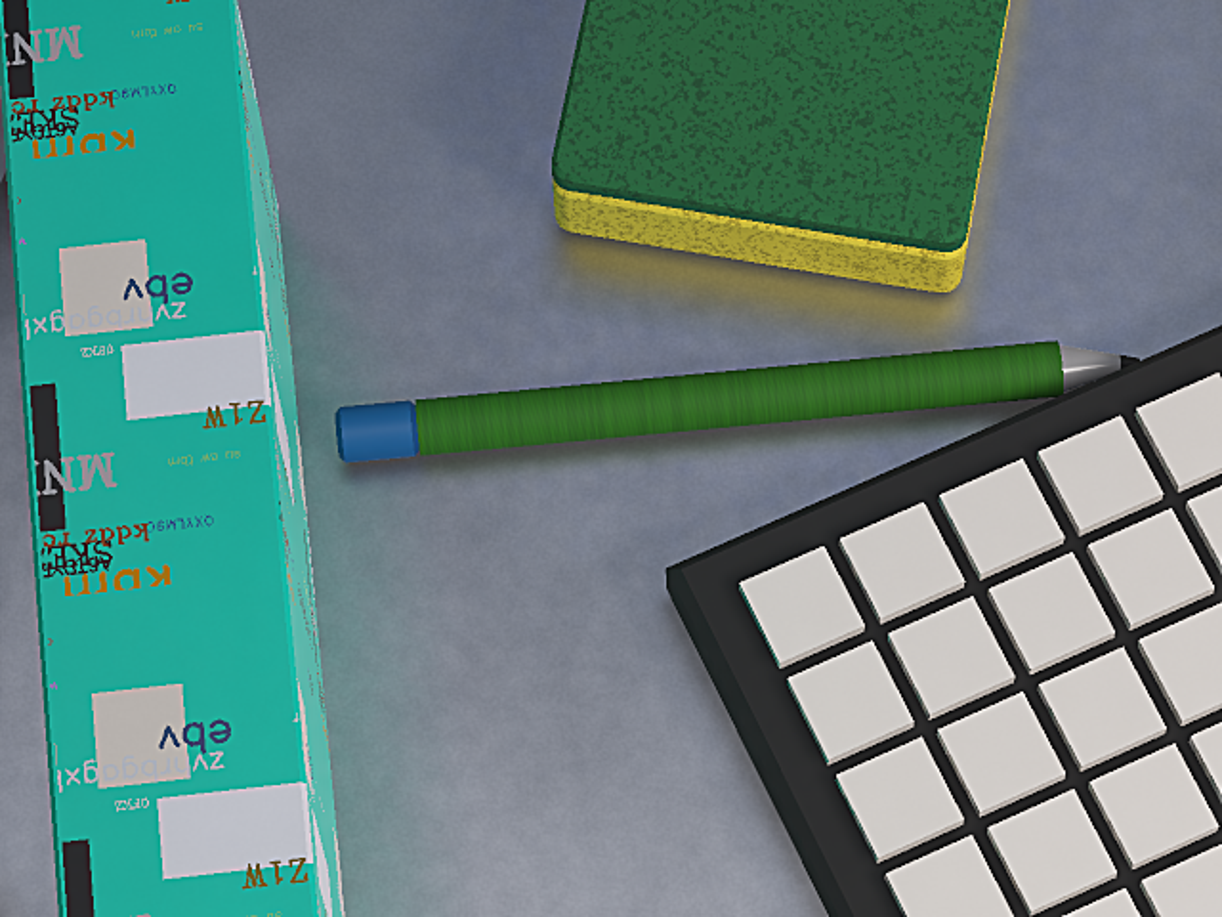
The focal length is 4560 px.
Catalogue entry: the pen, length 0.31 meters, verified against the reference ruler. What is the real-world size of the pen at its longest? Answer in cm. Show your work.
Actual span = 31.0 cm (as stated)
Answer: 31.0 cm
